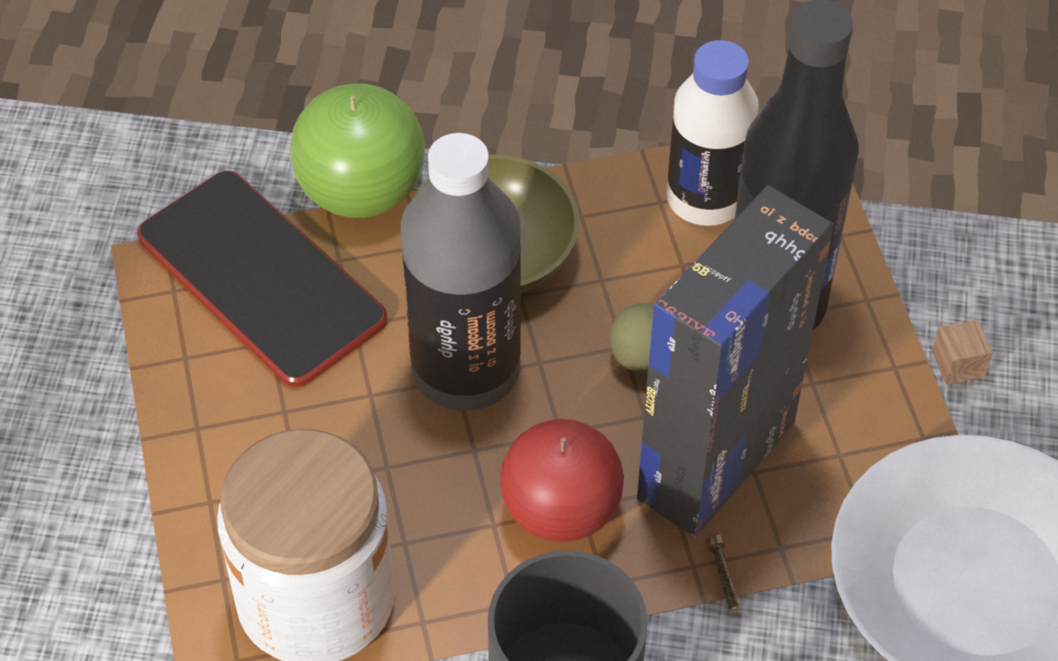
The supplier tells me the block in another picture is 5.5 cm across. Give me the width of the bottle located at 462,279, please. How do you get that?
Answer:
Distance from the camera ≈ 110.1 cm
Edge pixels: (403, 271), (520, 271)
Size in pixels = 520 − 403 = 117 px
Focal length ≈ 2100 px
Actual size = distance from the camera × size in pixels ÷ focal length = 110.1 × 117 ÷ 2100 = 6.1 cm
